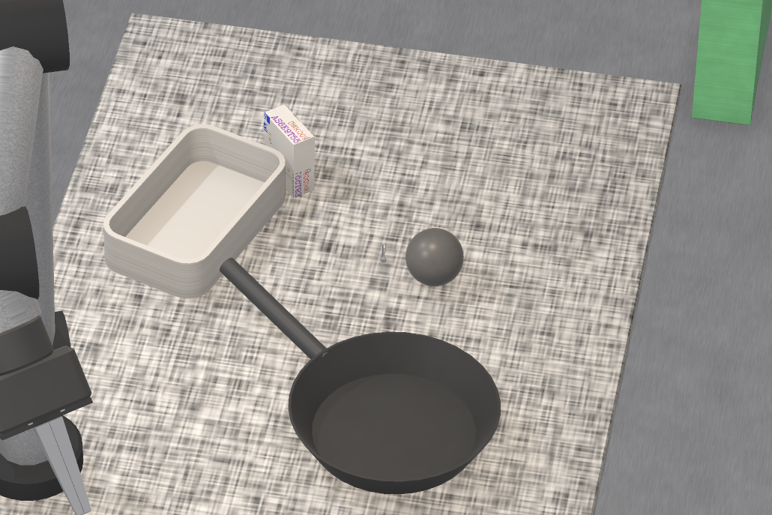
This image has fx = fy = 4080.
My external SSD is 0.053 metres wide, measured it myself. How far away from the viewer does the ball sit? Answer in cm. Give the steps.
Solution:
Real size ≈ 6.7 cm
Edges: (405, 257), (463, 257)
Size in pixels = 463 - 405 = 58 px
Distance from the camera = focal length * real size / size in pixels = 4080 * 6.7 / 58 = 471.3 cm
